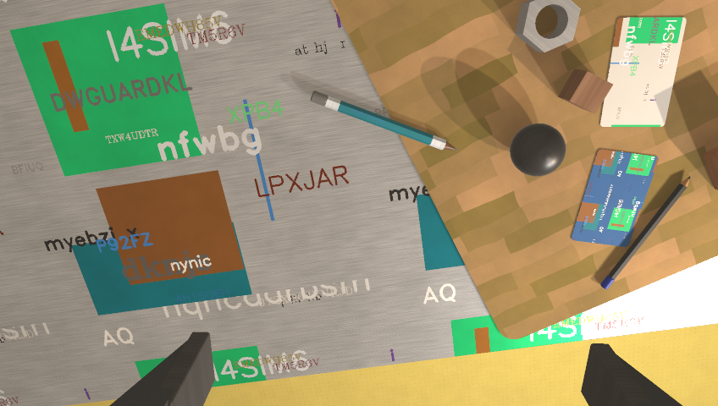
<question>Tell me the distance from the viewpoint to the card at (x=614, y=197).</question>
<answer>About 43.1 centimetres.</answer>
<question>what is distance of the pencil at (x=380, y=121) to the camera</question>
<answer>The depth is 40.2 centimetres.</answer>
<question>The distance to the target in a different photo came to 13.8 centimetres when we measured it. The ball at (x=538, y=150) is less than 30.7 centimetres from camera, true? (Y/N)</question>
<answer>N.</answer>
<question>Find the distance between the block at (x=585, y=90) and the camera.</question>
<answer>The camera is 37.7 centimetres from the block at (x=585, y=90).</answer>
